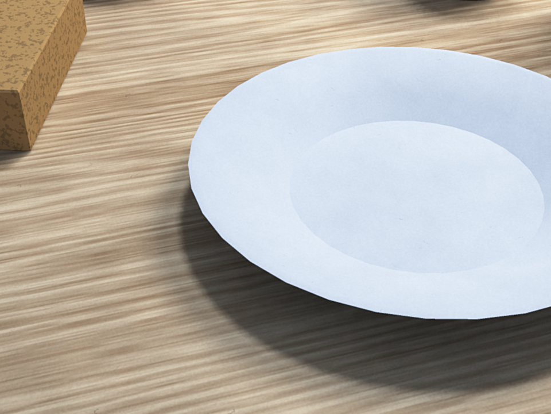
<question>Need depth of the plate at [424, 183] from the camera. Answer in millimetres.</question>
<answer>333</answer>
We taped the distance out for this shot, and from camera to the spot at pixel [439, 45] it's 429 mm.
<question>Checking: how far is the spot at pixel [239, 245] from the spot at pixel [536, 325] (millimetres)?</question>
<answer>98</answer>
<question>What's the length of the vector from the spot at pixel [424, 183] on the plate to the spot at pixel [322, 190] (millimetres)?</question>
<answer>39</answer>
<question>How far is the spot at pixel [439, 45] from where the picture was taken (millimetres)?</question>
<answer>429</answer>
